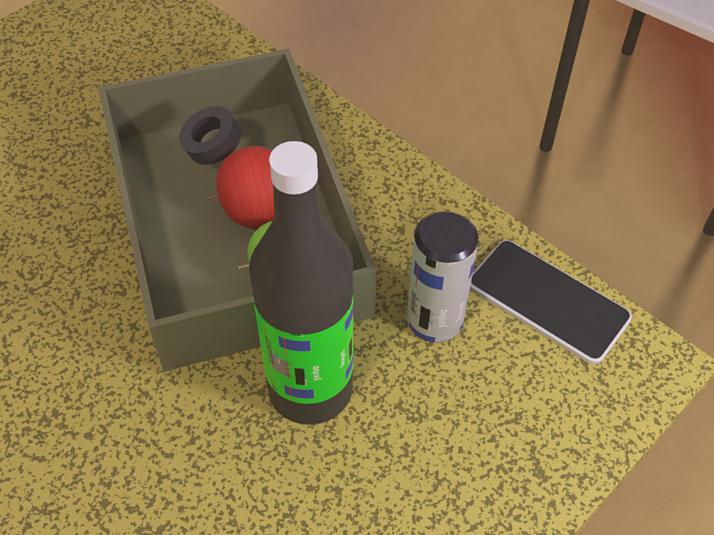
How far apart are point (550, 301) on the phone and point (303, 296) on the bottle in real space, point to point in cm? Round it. 31 cm.
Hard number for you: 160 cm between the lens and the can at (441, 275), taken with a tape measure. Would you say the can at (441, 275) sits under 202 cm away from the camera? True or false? True.
